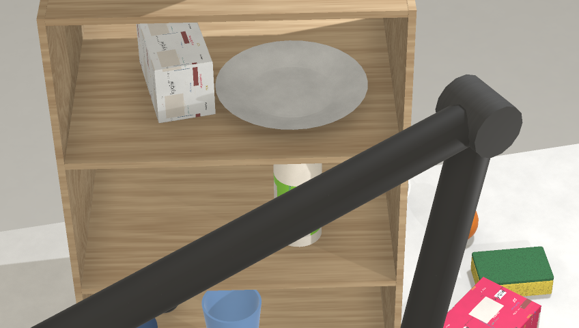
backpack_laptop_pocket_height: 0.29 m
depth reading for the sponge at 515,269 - 2.05 m
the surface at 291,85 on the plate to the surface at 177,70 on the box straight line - 0.16 m
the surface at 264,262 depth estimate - 1.82 m
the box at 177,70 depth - 1.68 m
